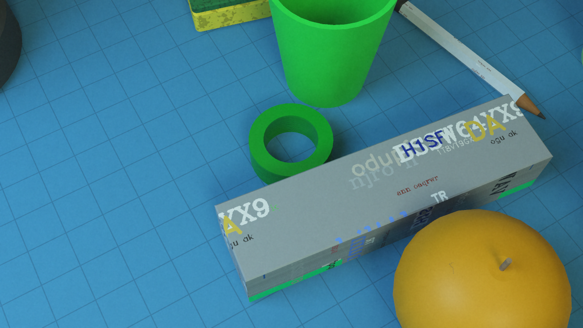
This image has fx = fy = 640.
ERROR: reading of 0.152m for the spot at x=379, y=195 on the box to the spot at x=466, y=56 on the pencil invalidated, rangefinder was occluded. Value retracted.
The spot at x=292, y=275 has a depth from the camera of 0.334m.
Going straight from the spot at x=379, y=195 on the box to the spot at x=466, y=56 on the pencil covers 0.134m.
